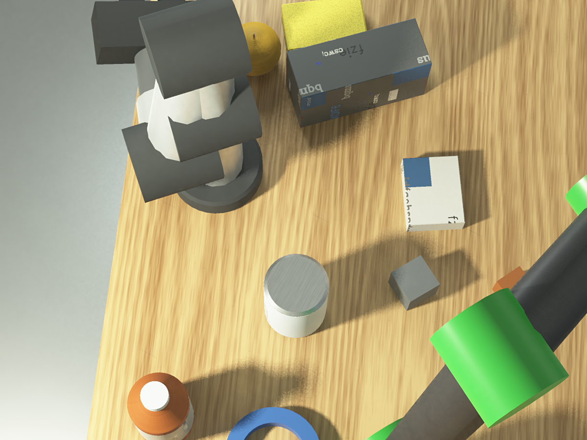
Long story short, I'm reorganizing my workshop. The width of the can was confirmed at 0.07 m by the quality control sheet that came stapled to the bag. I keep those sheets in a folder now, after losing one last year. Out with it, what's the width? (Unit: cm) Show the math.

Actual size = 7.0 cm (your figure)
So the width is 7.0 cm.
